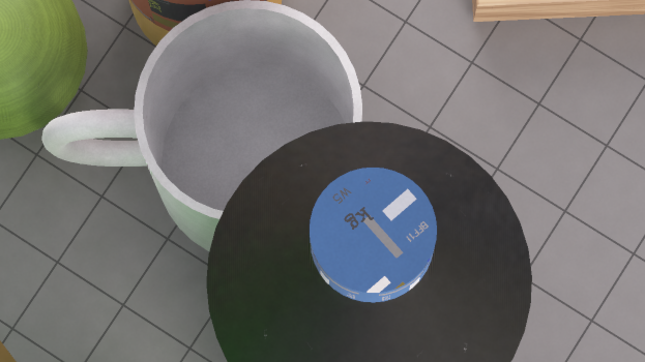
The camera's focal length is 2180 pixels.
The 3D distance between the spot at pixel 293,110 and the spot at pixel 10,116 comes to 11 centimetres.
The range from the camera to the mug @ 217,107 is 83 centimetres.
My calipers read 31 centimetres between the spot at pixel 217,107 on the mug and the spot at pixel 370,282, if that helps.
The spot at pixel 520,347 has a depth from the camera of 77 centimetres.
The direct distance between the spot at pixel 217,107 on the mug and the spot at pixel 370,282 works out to 31 centimetres.
